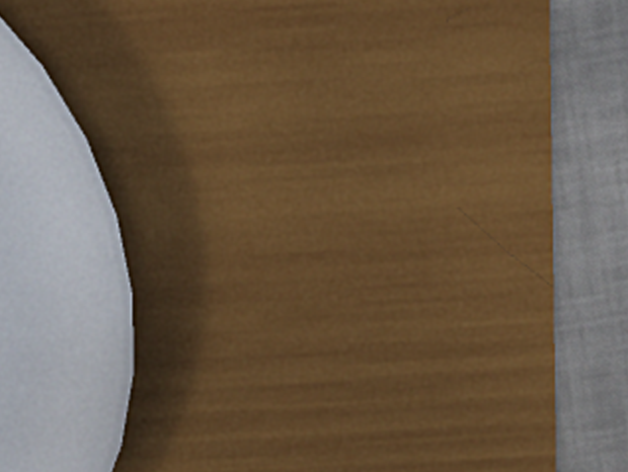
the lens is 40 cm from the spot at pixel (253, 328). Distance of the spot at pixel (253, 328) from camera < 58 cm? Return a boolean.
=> True
